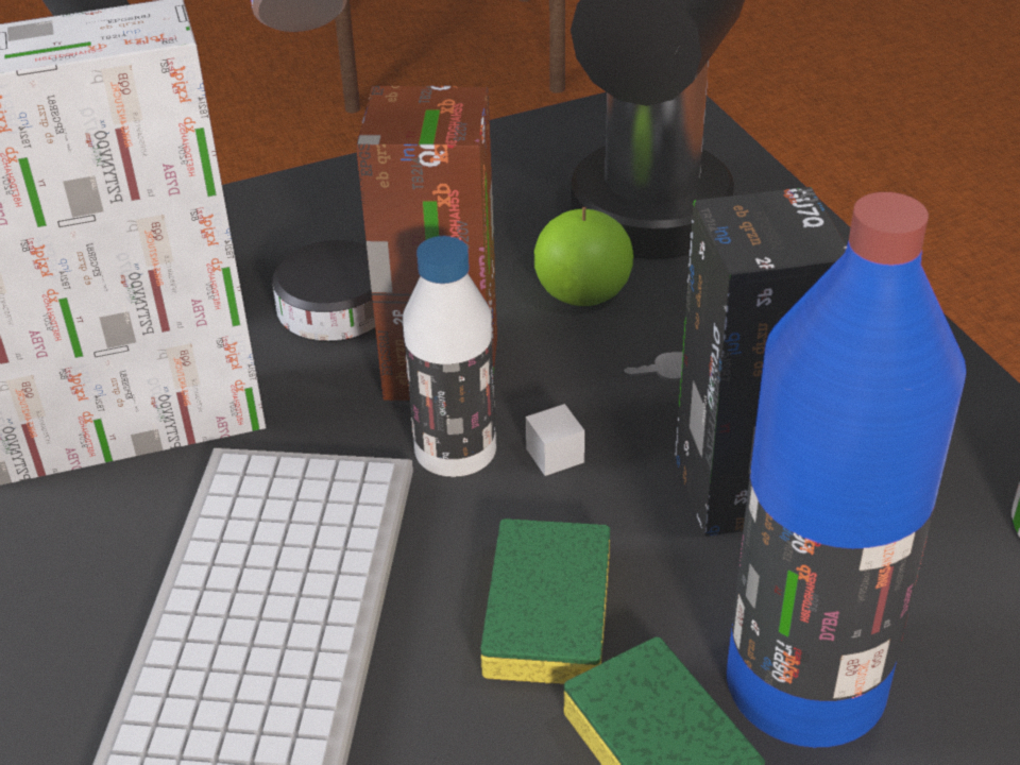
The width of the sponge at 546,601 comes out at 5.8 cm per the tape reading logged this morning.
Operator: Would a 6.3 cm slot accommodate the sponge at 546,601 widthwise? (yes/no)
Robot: yes
